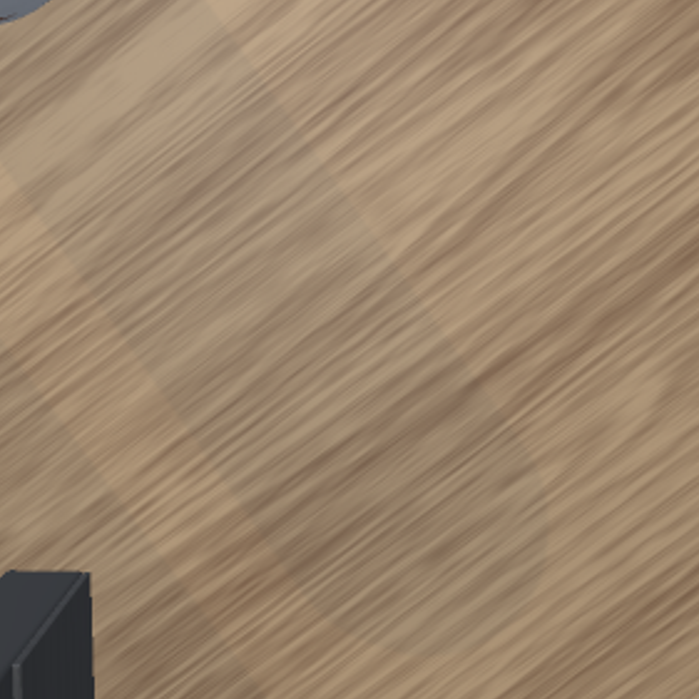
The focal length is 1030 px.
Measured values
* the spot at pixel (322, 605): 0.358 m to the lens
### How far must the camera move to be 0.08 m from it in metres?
0.278 m

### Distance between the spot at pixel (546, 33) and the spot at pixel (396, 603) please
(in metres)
0.193 m

